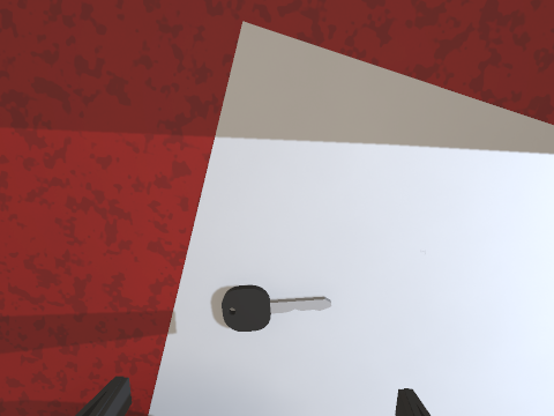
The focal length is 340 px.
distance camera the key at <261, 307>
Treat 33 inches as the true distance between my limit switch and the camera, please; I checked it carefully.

~6.8 inches

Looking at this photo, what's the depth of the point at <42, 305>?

~7.1 inches

